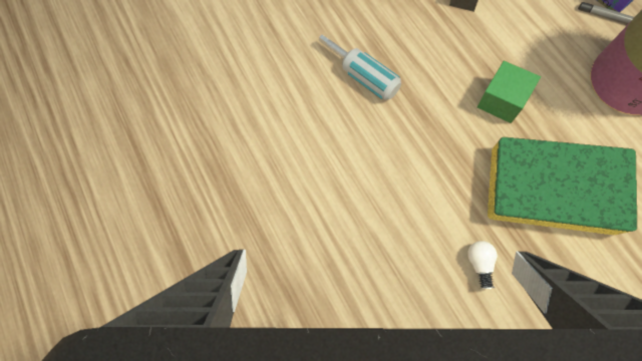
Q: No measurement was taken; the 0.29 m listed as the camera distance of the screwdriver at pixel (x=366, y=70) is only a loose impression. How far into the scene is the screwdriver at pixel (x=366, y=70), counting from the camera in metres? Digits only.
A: 0.35
